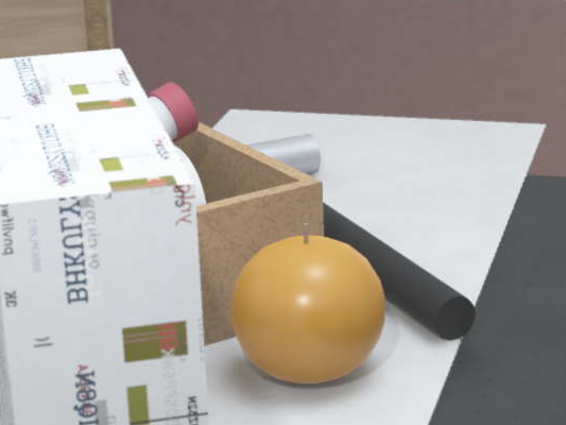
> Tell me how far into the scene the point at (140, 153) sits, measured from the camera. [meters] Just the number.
0.546
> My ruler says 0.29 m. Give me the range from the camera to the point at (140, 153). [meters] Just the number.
0.29
